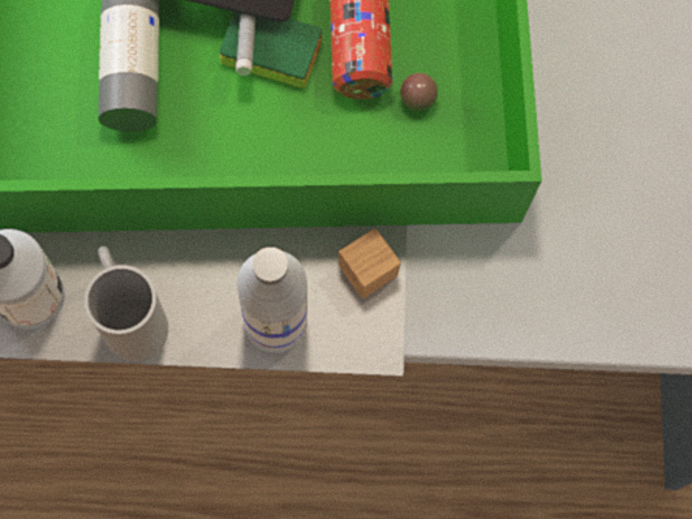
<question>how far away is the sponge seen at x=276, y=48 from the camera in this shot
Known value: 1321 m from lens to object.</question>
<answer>I think there's been a mix-up: it looks like 1321 mm, not 1321 m.</answer>
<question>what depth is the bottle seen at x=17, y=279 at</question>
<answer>1144 mm</answer>
